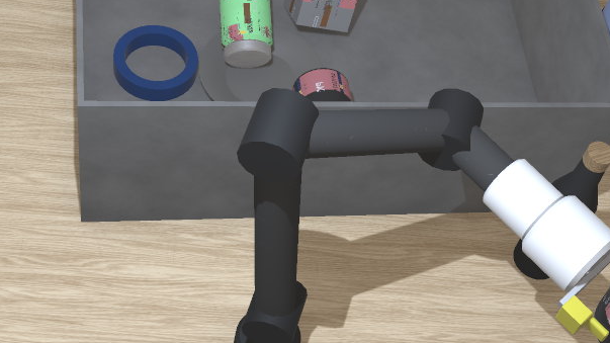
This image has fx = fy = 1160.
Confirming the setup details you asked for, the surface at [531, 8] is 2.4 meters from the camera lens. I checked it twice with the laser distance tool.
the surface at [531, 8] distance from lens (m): 2.4
